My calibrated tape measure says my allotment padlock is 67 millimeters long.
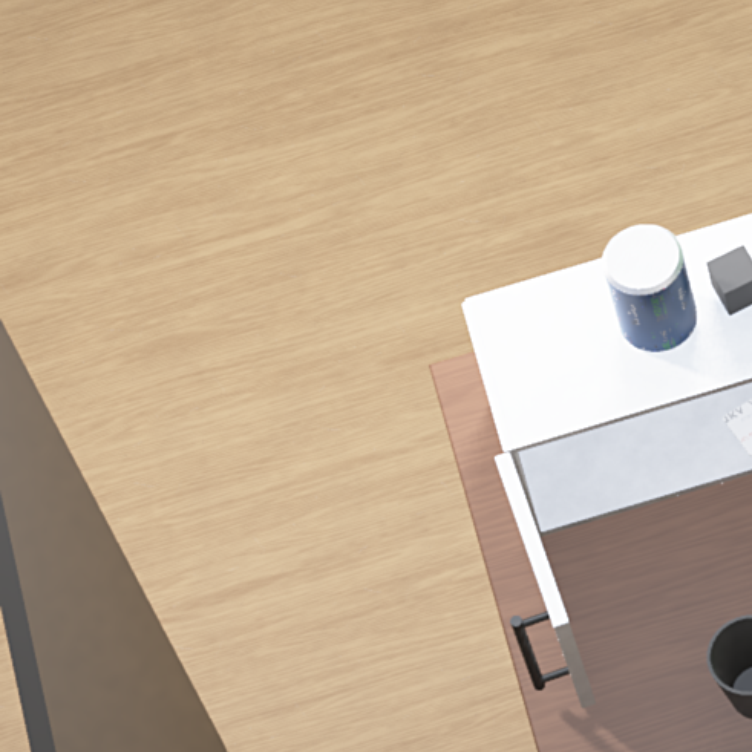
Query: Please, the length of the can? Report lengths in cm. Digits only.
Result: 12
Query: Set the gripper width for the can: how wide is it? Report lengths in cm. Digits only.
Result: 7
